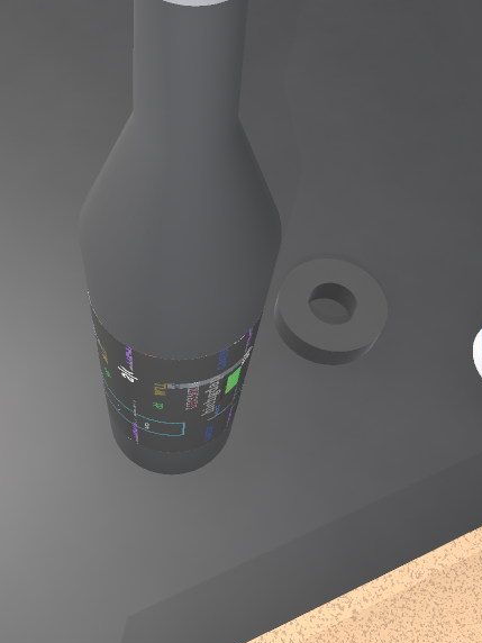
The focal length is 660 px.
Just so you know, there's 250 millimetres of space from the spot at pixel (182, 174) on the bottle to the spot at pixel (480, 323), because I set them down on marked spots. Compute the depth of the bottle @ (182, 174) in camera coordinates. 155 millimetres
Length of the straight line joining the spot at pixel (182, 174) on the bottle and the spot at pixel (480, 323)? 250 millimetres
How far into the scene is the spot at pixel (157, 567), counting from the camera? 278 millimetres
